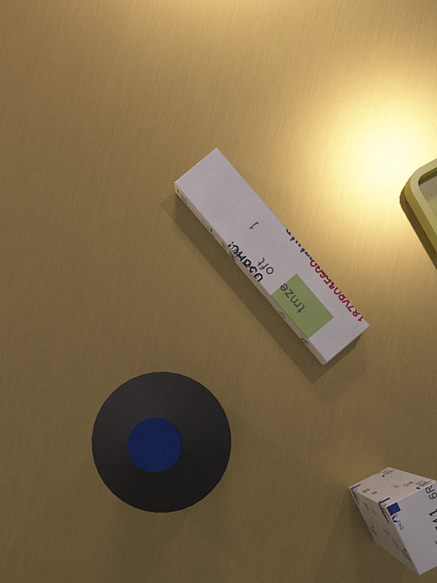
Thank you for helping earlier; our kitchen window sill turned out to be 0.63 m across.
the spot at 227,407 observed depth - 0.93 m
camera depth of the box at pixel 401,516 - 0.72 m
